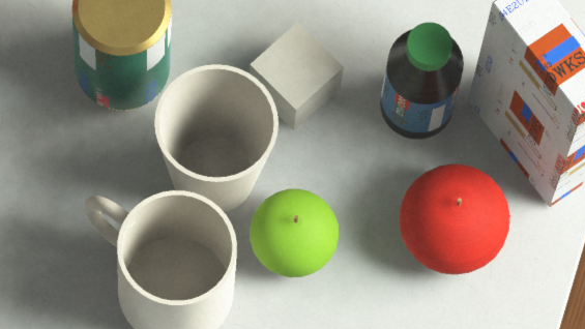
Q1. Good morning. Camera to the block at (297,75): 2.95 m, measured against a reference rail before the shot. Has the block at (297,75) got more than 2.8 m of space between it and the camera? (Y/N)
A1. Y

